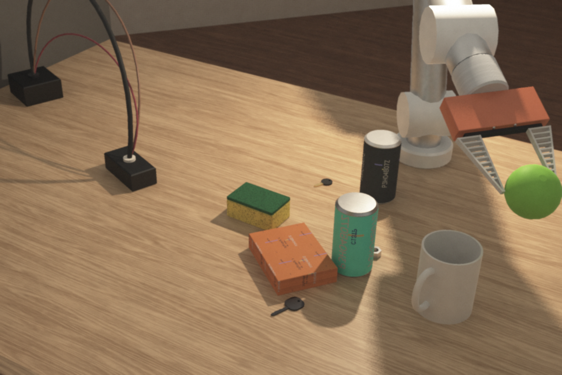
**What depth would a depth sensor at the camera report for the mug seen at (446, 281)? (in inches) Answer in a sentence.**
Its depth is about 42.5 inches.

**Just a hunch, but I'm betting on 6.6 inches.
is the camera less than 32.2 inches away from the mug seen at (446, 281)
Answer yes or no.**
No.

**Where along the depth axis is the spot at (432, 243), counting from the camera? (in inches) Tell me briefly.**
Maybe 44.8 inches.

